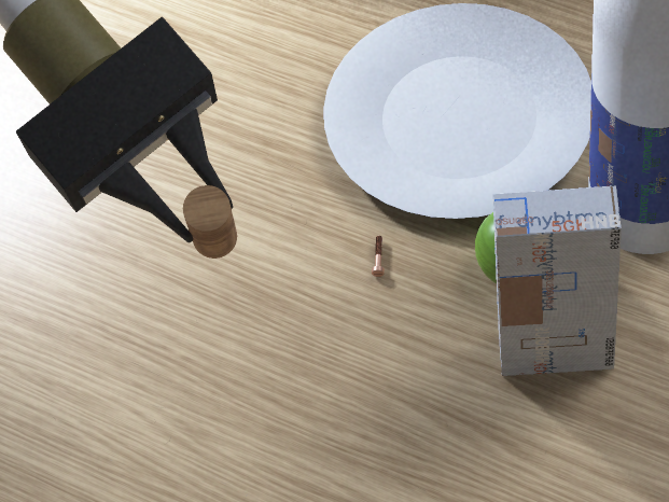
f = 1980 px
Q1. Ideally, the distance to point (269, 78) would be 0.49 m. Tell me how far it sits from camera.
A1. Around 1.61 m.

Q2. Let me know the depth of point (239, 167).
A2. Around 1.56 m.

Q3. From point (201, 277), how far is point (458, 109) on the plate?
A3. Around 0.25 m.

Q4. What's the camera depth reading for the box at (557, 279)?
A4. Around 1.33 m.

